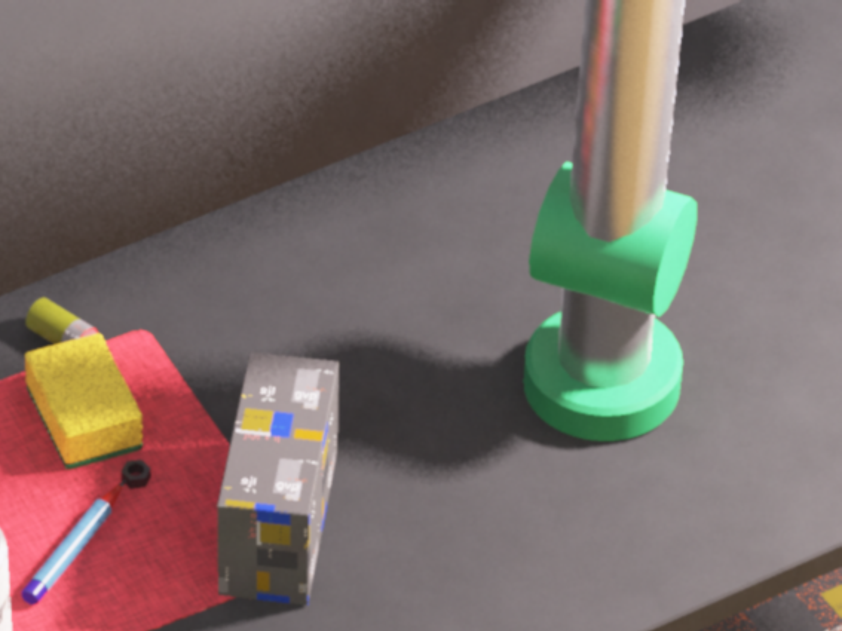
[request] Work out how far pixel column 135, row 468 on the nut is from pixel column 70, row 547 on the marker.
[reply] 0.1 metres
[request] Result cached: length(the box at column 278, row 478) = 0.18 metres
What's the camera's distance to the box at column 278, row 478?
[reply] 3.37 metres
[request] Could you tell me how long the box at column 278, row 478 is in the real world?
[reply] 0.18 metres
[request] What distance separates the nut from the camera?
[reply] 3.5 metres
